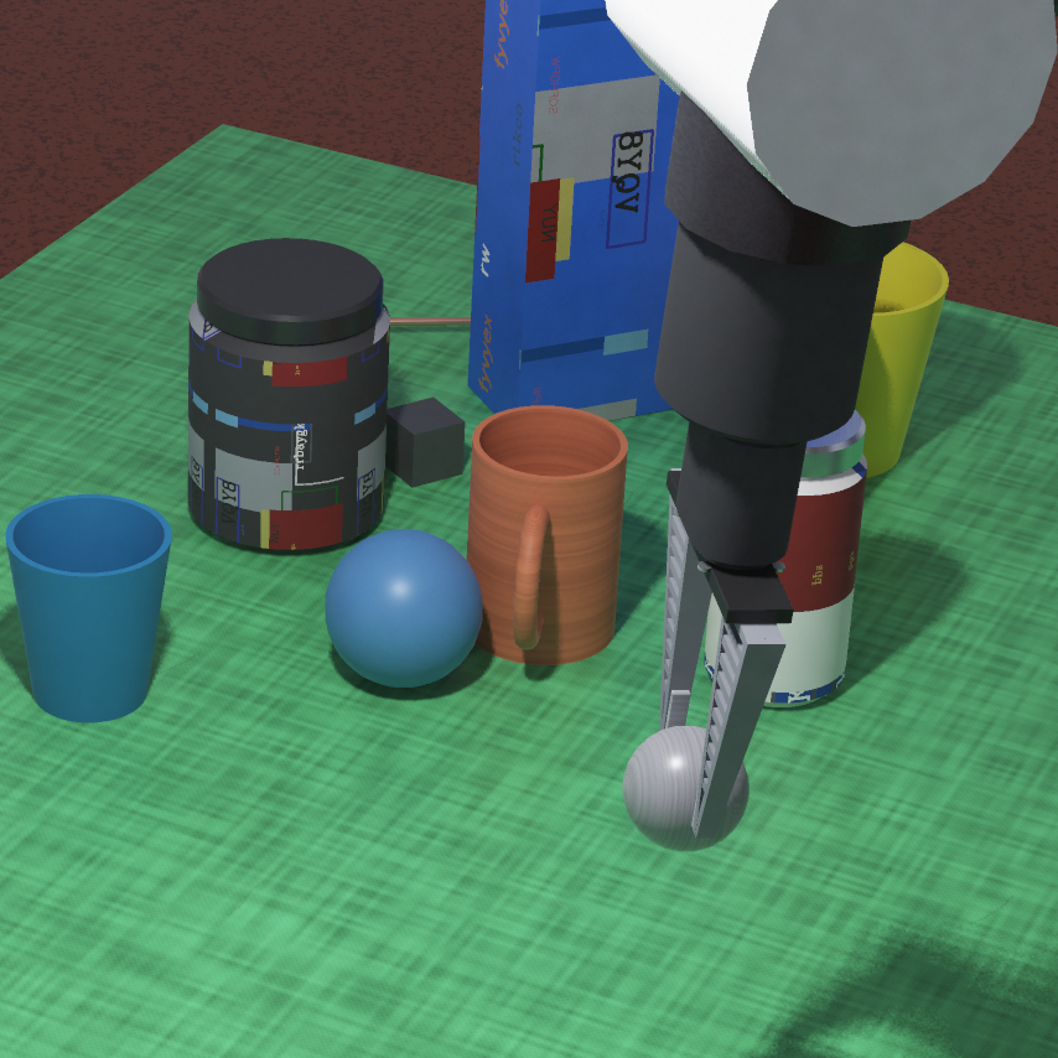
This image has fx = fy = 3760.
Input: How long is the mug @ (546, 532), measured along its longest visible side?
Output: That's around 0.4 feet.
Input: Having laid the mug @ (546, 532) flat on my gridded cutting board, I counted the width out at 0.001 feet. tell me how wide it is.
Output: Roughly 0.2 feet. The 0.001 feet figure must have the wrong number or unit.
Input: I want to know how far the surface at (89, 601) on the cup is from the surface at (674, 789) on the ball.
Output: Roughly 1.2 feet in a straight line.
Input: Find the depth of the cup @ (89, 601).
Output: 5 feet from the camera.
